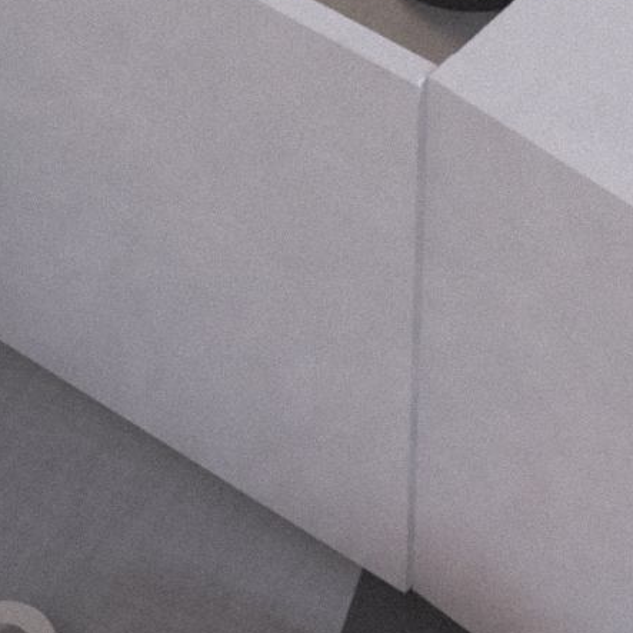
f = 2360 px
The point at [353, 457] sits 125 centimeters from the camera.
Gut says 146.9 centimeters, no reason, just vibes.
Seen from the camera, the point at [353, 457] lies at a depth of 125 centimeters.
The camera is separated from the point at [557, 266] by 100.3 centimeters.
